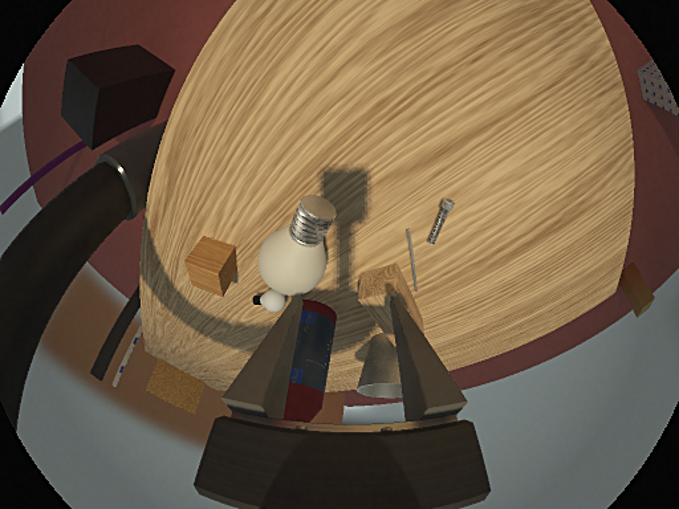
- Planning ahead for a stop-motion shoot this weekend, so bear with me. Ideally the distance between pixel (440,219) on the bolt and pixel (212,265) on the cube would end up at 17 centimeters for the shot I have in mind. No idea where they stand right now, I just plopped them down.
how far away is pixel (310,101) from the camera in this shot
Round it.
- 12 centimeters.
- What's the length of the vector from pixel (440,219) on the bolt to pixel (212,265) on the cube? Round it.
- 20 centimeters.
